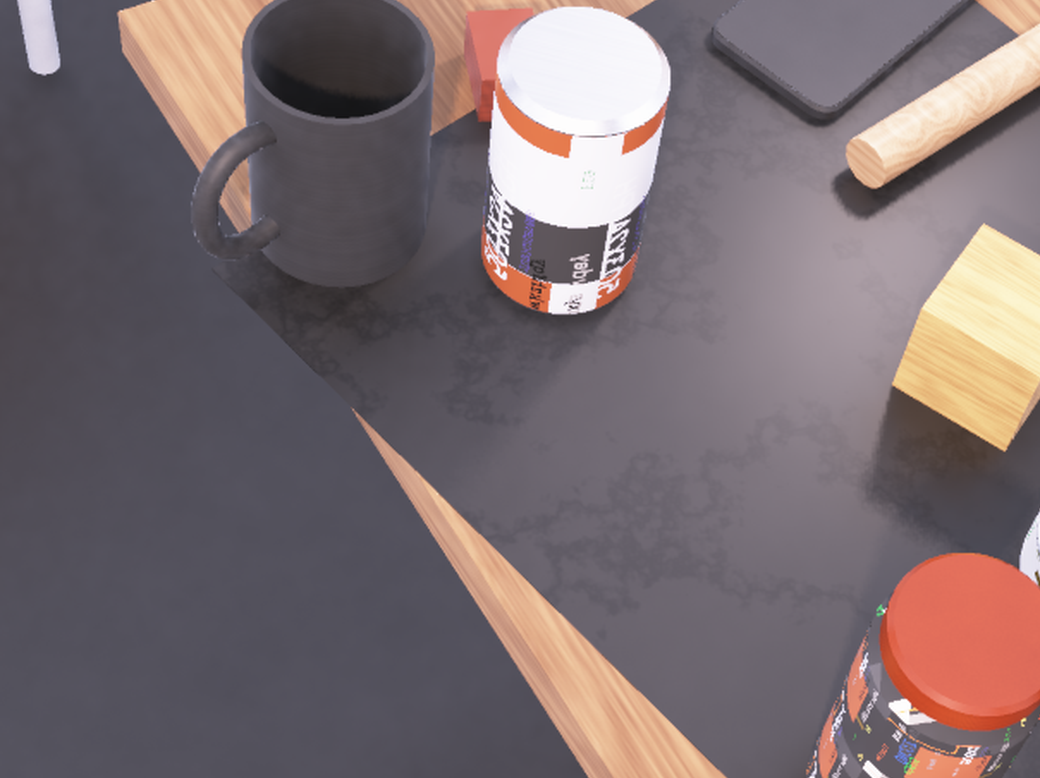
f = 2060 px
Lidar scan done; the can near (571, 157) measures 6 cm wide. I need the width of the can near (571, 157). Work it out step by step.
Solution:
True size ≈ 6.0 cm (given)
No estimate is needed, so the answer is 6.0 cm.
